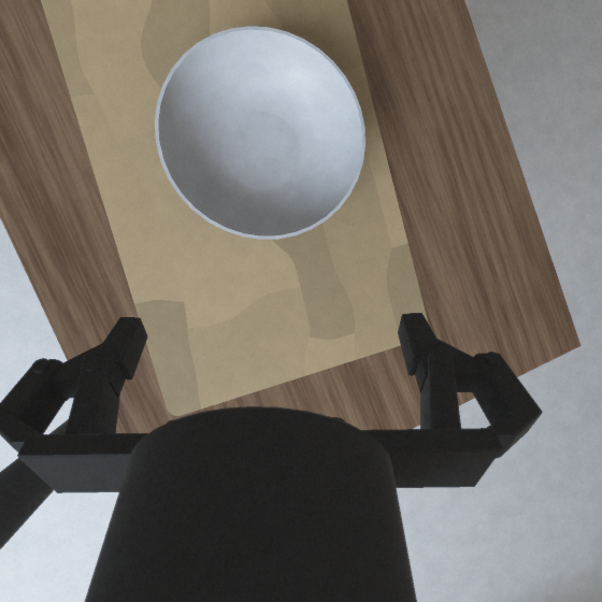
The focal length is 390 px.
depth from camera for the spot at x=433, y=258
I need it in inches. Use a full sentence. The camera sees the spot at x=433, y=258 at a depth of 17 inches.
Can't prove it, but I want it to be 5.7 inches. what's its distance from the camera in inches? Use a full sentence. The spot at x=433, y=258 has a depth from the camera of 17 inches.
